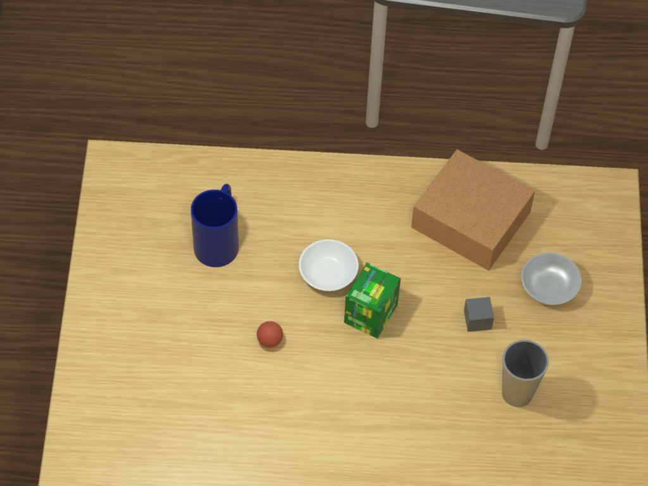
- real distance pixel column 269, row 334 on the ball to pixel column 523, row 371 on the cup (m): 0.38
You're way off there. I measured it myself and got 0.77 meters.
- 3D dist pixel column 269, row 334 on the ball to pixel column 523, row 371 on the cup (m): 0.77
